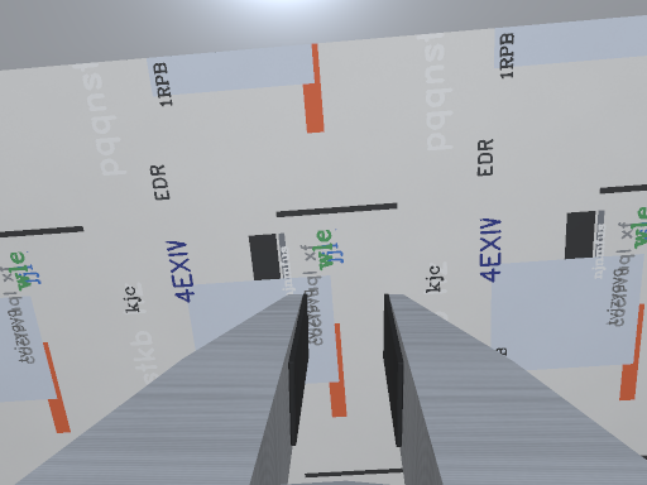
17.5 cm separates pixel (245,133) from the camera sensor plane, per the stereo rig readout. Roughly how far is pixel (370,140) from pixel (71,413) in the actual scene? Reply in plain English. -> Straight line: 14.8 cm.
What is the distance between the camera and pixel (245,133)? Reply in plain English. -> It's 17.5 cm away.
